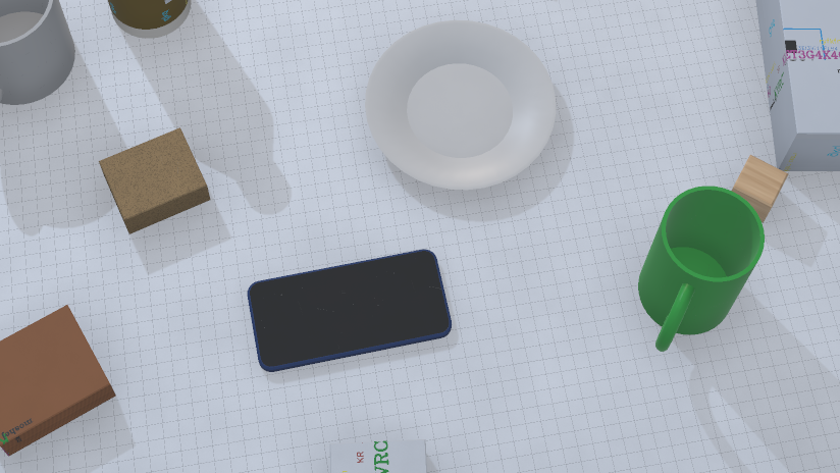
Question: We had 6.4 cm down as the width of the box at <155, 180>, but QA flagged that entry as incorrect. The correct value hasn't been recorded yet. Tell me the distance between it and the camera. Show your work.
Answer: Actual size ≈ 6.6 cm
Opposite edges: (114, 197), (196, 162)
Apparent size = √((196 − 114)² + (197 − 162)²) = 89 px
Focal length ≈ 1540 px
Depth = focal length × actual size / apparent size = 1540 × 6.6 / 89 = 114.2 cm
